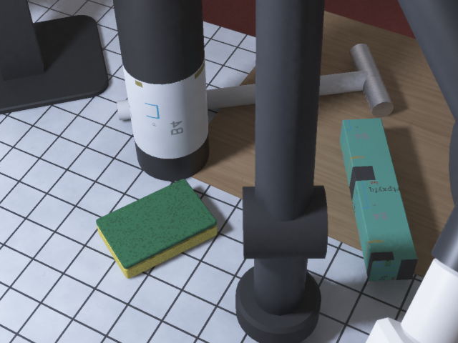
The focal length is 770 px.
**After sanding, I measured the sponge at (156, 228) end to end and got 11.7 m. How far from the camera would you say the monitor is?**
about 101.6 centimetres

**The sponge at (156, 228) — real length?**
About 11.7 centimetres, going by the photo. Is 11.7 m a typo?

